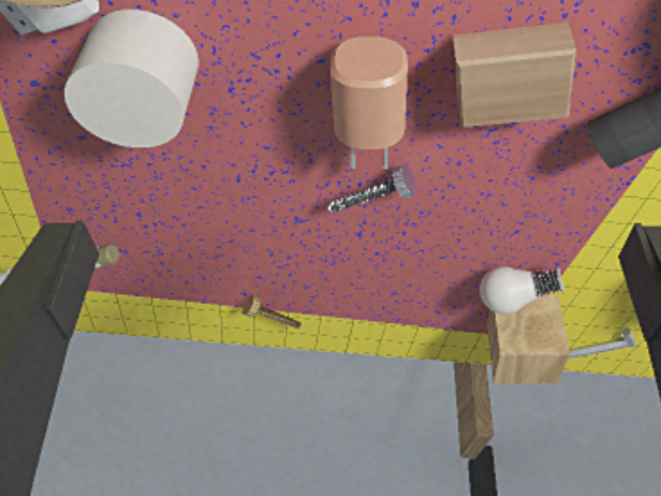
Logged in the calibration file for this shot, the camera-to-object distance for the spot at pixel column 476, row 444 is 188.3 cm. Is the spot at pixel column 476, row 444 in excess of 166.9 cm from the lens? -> Yes
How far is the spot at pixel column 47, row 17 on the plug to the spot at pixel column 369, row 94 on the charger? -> I get 14 cm.
